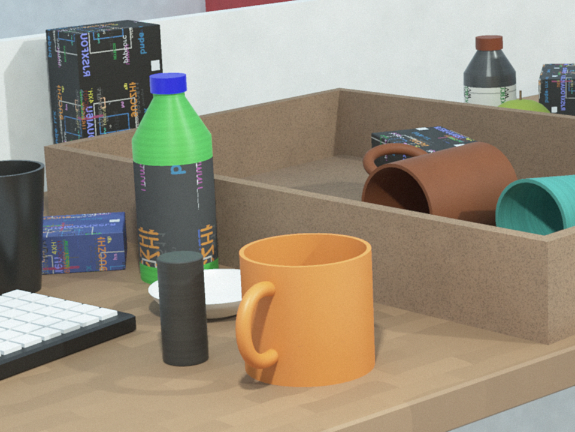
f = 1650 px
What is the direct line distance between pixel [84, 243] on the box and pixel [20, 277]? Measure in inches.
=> Somewhere around 3.2 inches.
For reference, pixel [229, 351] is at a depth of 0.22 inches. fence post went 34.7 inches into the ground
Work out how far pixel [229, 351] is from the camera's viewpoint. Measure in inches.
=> That 0.22 inches doesn't fit this picture. I'd estimate 46.6 inches.
